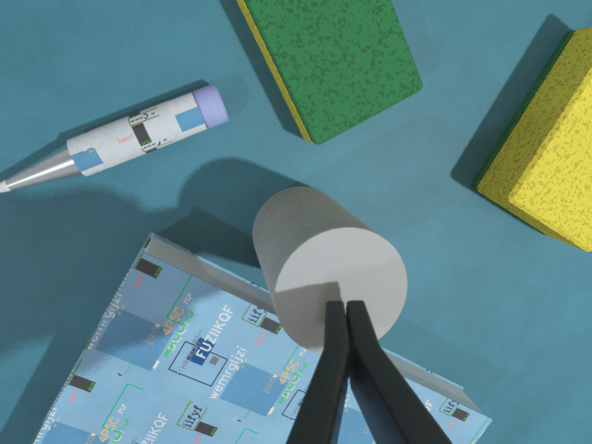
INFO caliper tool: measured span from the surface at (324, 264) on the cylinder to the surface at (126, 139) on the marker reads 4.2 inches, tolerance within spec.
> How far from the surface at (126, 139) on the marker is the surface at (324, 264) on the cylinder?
4.2 inches
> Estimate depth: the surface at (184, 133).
8 inches
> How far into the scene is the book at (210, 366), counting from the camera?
8.6 inches
